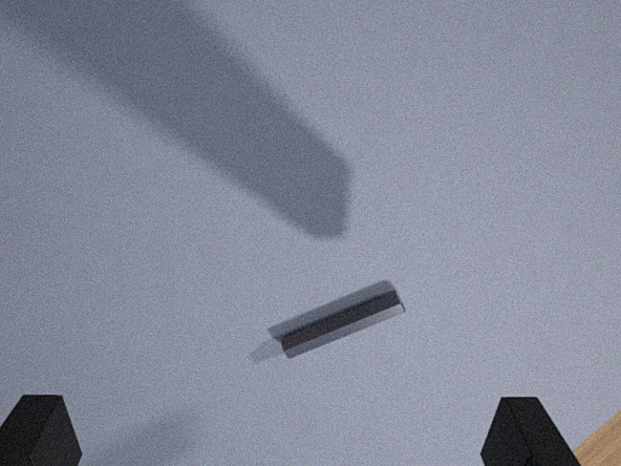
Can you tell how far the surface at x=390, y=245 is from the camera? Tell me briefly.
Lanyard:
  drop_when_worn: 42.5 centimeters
16.5 centimeters, roughly.
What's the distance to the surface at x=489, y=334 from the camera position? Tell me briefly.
It's about 19.1 centimeters away.
